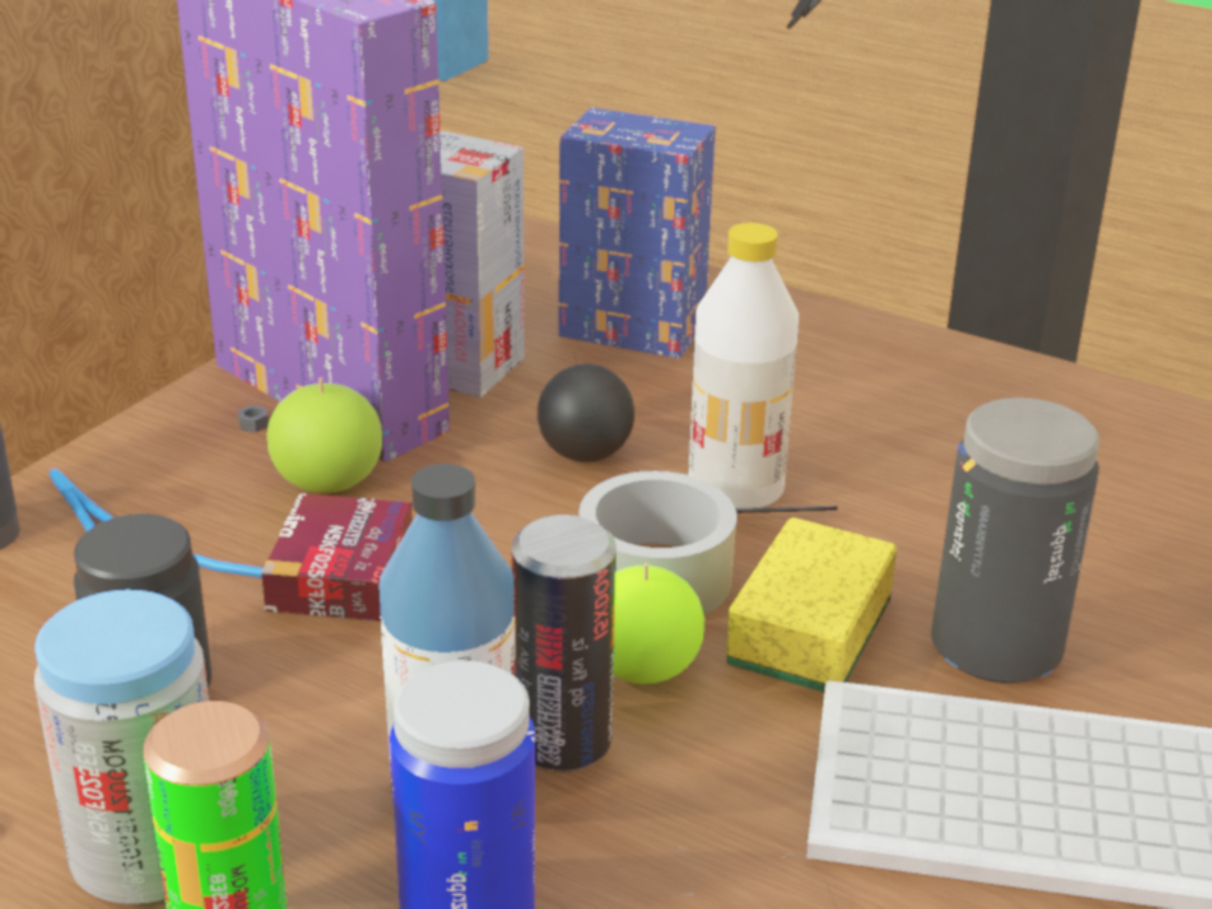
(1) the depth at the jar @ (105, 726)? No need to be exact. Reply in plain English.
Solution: Measured from the camera, the jar @ (105, 726) is 79 centimetres away.
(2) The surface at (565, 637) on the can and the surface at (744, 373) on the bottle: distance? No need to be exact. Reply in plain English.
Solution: Going straight from the surface at (565, 637) on the can to the surface at (744, 373) on the bottle covers 28 centimetres.
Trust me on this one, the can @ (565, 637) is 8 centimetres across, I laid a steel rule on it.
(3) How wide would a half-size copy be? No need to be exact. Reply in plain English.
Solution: That comes to 4 centimetres.
